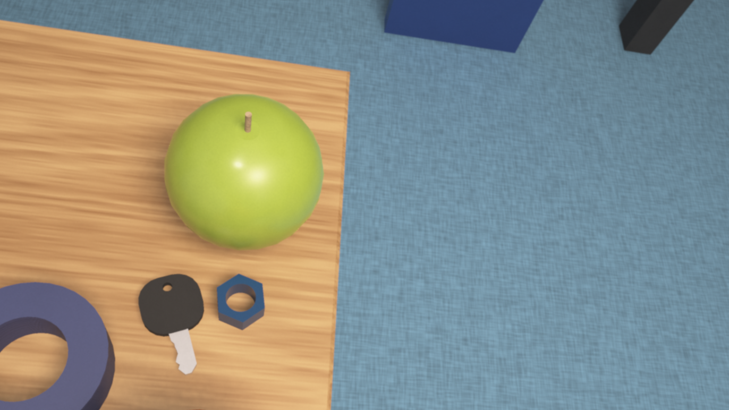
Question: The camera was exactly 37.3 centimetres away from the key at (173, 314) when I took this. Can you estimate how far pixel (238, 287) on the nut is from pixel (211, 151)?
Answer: Approximately 8.5 centimetres.

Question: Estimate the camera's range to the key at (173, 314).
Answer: 37.3 centimetres.

